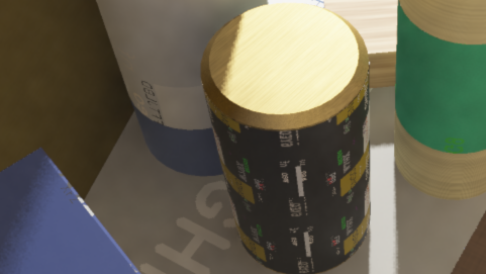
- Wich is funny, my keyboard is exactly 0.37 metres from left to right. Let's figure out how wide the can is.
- approx. 0.063 metres
